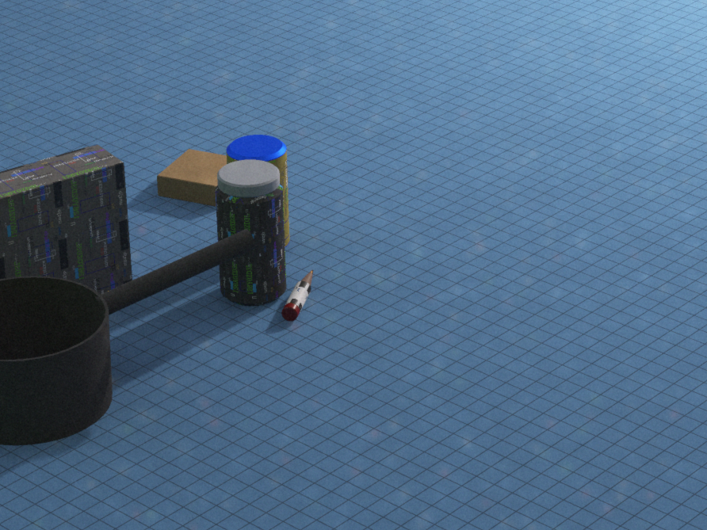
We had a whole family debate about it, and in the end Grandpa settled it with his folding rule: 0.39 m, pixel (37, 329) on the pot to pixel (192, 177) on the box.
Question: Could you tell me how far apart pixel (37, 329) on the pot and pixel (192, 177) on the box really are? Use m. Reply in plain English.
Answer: Straight-line distance, pixel (37, 329) on the pot to pixel (192, 177) on the box: 0.39 m.

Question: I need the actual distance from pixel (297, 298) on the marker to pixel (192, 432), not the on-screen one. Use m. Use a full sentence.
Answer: The vector from pixel (297, 298) on the marker to pixel (192, 432) has a length of 0.26 m.

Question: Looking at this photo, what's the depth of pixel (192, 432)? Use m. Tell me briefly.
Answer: The distance between the lens and pixel (192, 432) is 2.18 m.

